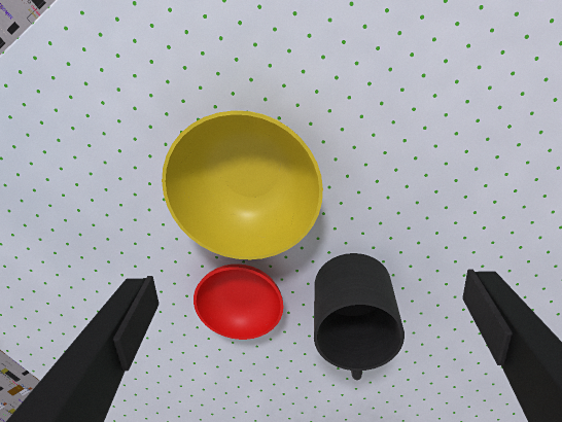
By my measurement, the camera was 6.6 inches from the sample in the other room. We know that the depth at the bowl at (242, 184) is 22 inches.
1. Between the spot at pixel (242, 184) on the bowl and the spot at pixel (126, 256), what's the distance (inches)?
8.4 inches
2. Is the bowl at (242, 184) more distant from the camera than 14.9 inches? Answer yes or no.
Yes
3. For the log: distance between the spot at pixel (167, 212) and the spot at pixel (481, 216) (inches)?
16.6 inches
